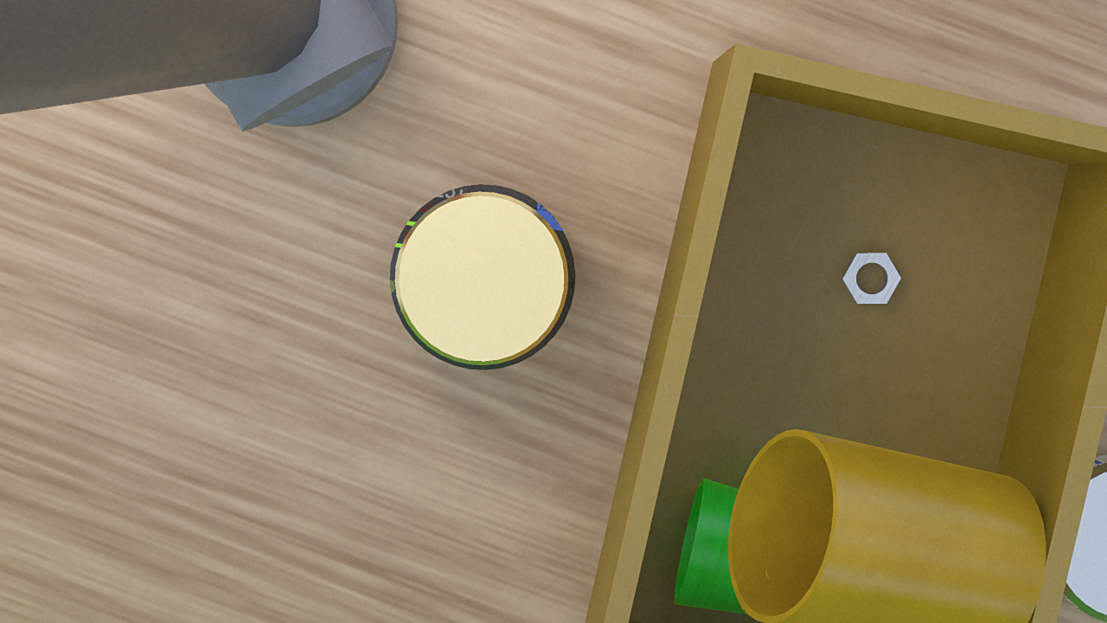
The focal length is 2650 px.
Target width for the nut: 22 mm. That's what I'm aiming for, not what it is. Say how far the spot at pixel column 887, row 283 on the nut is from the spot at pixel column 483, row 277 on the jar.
230 mm
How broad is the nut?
31 mm
